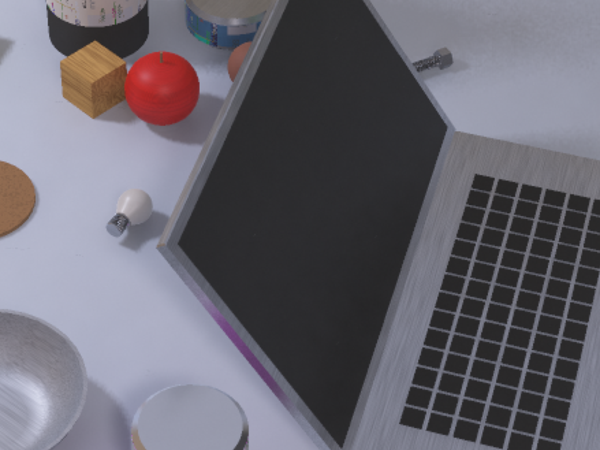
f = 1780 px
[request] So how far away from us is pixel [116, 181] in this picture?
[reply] 1.42 m
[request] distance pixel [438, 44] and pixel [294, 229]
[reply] 0.38 m
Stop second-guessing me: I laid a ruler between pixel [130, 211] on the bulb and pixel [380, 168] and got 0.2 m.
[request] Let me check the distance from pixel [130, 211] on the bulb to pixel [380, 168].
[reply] 0.2 m
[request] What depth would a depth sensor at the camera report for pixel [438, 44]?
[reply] 1.59 m
